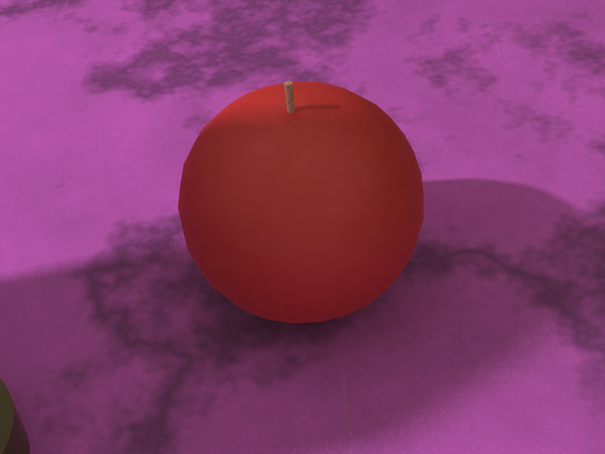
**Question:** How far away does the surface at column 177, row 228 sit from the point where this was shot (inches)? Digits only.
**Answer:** 15.7

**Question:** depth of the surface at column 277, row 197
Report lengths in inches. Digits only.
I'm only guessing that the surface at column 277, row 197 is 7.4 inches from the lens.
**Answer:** 12.1

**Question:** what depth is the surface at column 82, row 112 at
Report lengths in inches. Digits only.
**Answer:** 18.2

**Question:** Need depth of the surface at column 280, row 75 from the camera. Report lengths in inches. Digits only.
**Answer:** 18.5

